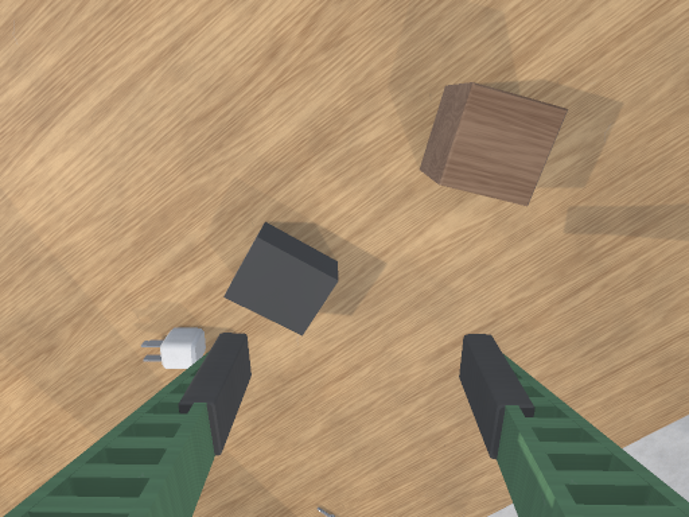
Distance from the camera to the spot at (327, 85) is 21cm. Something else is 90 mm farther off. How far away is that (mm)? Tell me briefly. That comes to 300 mm.
